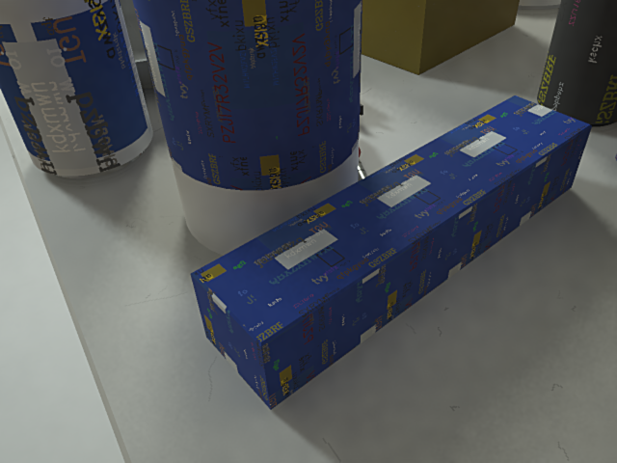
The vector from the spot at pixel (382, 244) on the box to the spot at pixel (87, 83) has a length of 16.9 cm.
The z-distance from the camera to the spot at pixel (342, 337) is 20 cm.
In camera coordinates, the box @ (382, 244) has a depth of 20 cm.
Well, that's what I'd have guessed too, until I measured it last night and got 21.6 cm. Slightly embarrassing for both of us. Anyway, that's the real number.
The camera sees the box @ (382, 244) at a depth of 21.6 cm.
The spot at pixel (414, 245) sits 21.7 cm from the camera.
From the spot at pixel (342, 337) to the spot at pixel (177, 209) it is 13.3 cm.
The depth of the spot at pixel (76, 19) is 27.1 cm.
